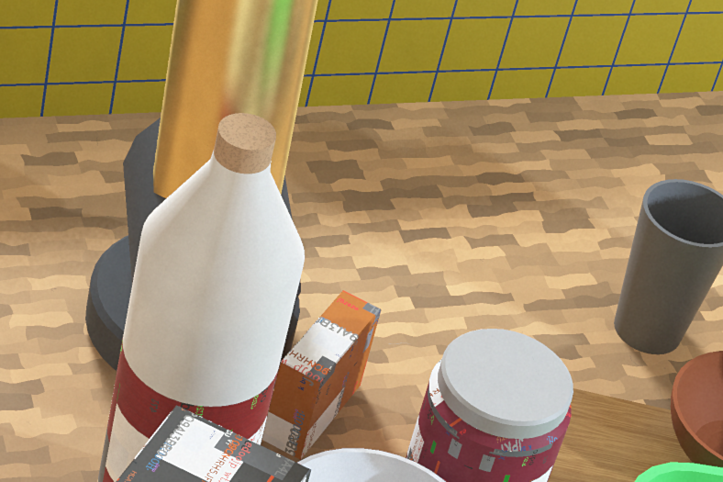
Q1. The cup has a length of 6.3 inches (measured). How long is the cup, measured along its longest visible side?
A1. 6.3 inches.

